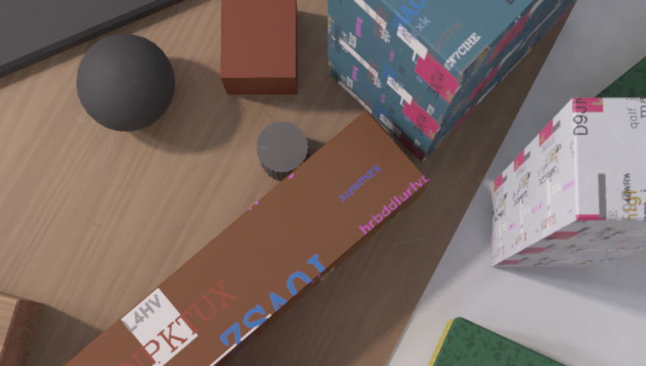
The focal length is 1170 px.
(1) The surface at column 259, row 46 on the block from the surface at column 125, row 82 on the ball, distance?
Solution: 5.9 cm
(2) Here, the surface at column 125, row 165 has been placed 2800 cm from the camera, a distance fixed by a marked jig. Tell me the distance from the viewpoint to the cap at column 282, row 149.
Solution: 50.3 cm
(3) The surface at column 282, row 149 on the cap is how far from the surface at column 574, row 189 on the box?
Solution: 18.4 cm
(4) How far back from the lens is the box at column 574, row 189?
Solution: 34.4 cm
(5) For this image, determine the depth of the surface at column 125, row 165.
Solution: It looks closer to 53 cm, so I'd double-check that 2800 cm.
